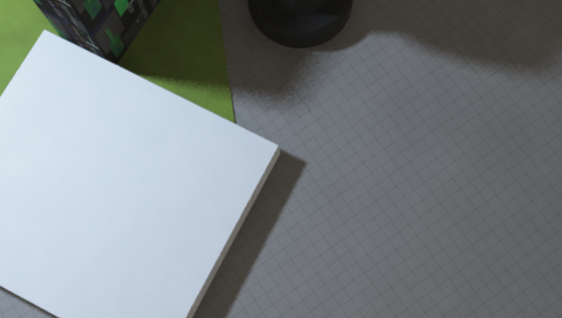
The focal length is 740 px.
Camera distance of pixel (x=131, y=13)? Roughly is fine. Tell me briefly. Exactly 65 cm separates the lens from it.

That's 65 cm.

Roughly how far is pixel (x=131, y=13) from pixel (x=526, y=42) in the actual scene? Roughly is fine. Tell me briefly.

36 cm

